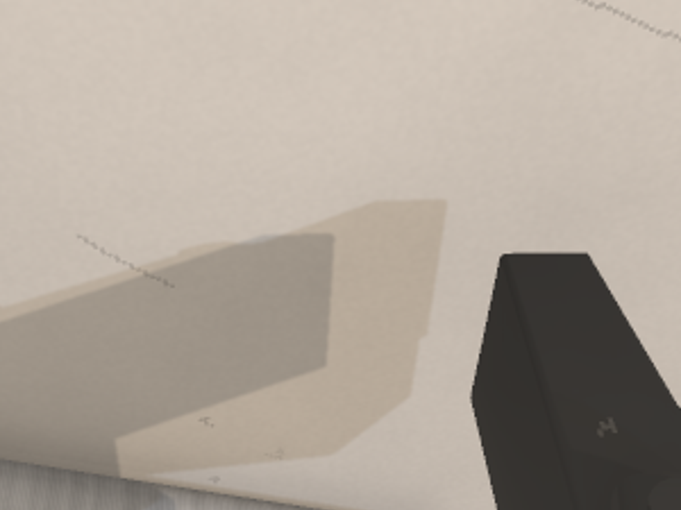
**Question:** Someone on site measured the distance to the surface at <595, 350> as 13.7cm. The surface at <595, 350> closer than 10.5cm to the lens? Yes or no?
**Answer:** No

